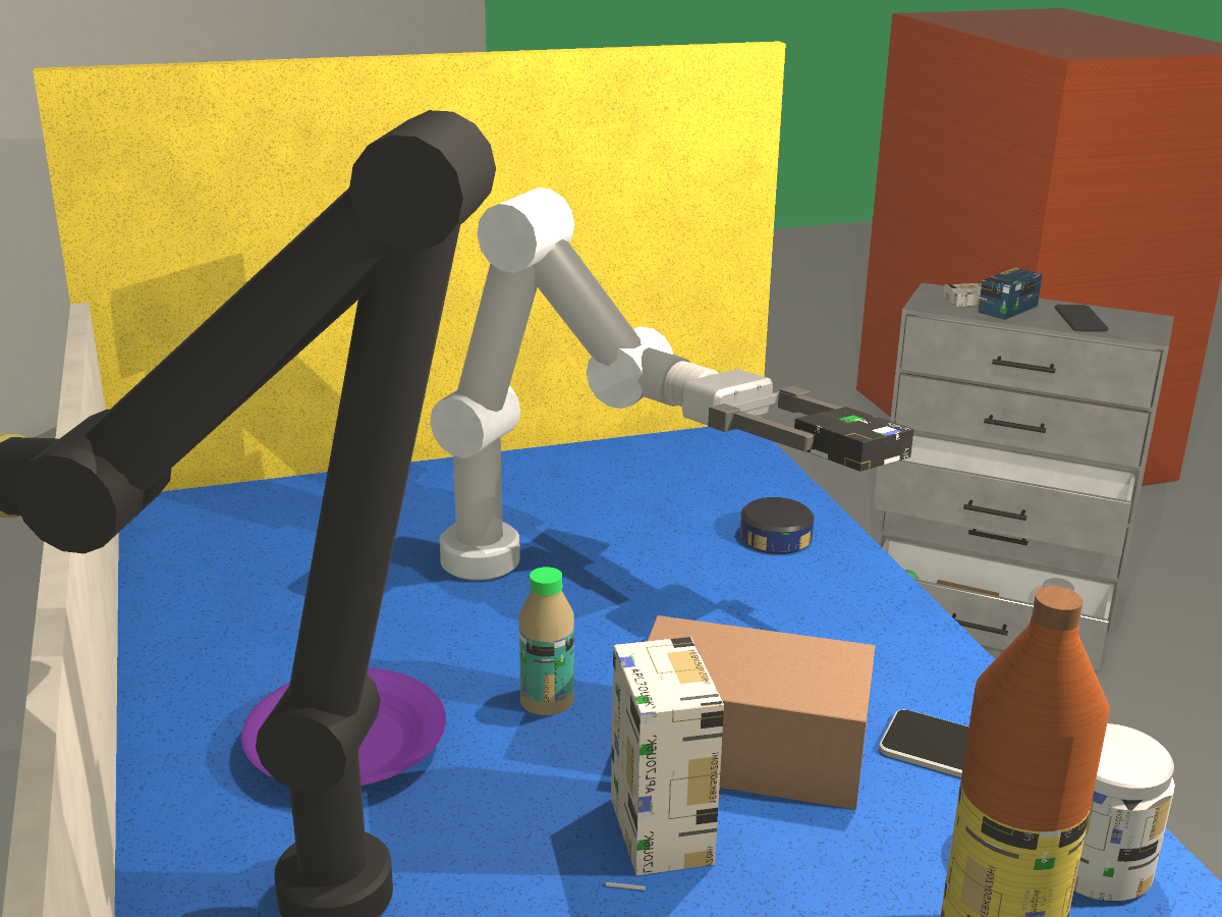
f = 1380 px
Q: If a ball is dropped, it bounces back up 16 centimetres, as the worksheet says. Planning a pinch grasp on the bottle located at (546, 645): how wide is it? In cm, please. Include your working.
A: Depth ≈ 127.5 cm
Opposite edges: (519, 641), (572, 641)
Size in pixels = 572 − 519 = 53 px
True size = depth × size in pixels ÷ focal length = 127.5 × 53 ÷ 1380 = 4.9 cm
